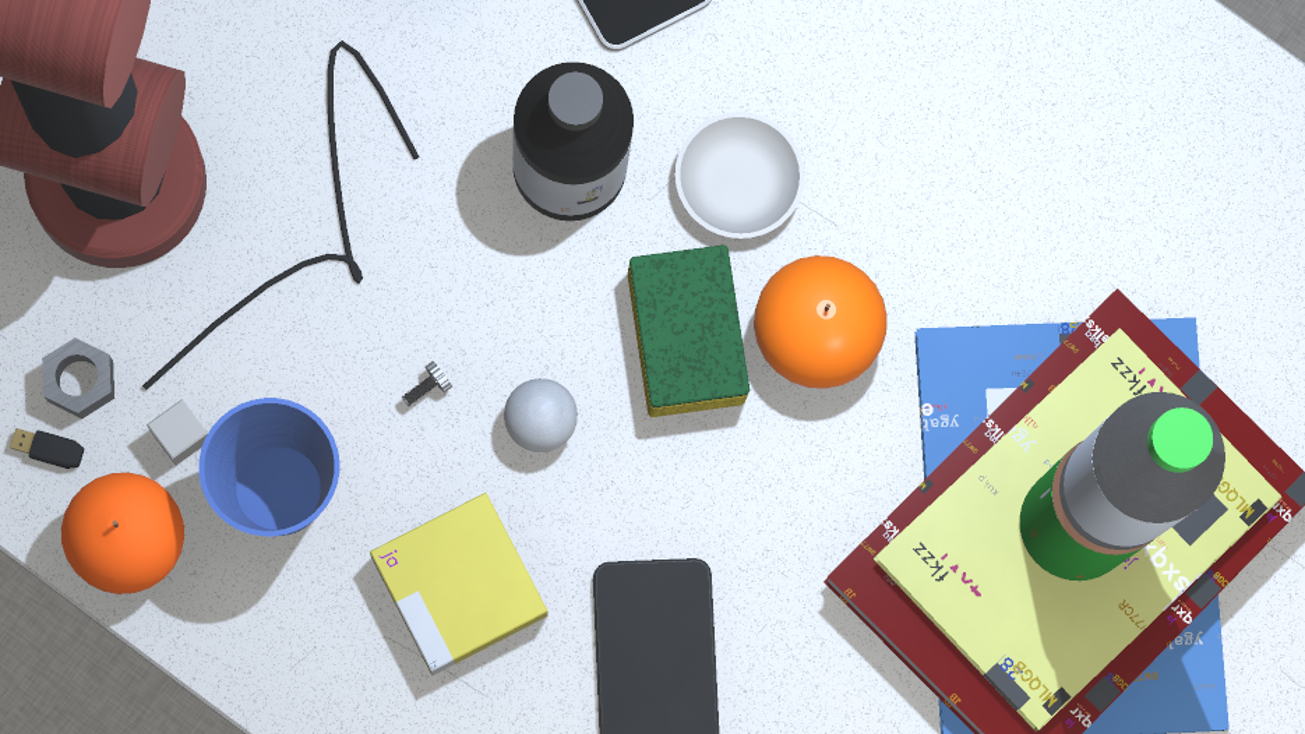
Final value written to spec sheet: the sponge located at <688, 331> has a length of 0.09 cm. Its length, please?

0.09 cm can't be right. It looks like about 0.09 metres.

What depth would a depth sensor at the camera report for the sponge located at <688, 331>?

1.92 metres

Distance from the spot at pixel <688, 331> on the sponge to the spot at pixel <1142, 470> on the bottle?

0.36 metres

